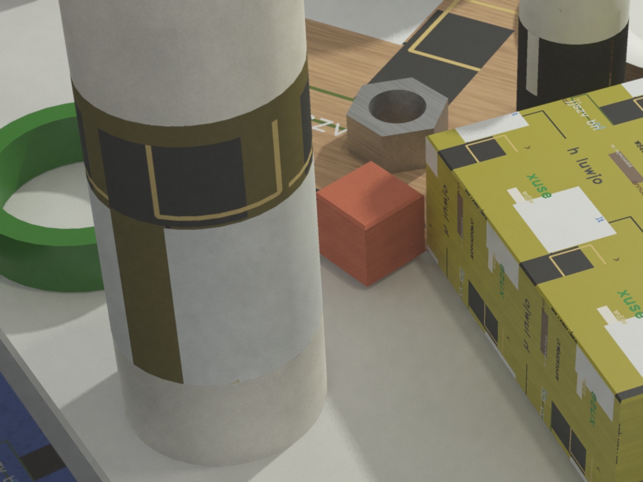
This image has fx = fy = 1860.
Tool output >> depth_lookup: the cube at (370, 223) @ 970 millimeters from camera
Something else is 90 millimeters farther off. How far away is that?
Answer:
1060 millimeters
